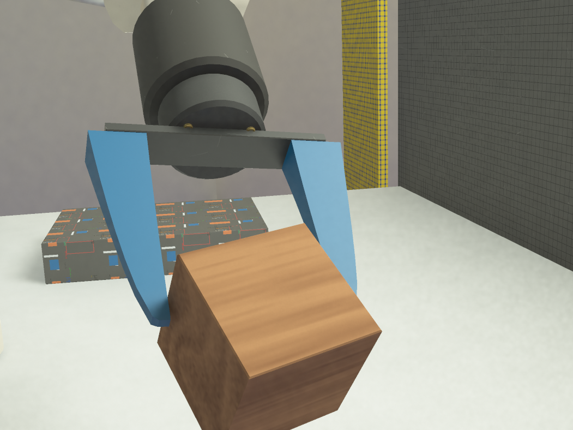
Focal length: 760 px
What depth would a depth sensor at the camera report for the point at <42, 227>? 1283 mm
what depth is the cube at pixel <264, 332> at 291 mm
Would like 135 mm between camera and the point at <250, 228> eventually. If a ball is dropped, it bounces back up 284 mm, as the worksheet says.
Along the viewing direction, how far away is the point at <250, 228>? 1000 mm
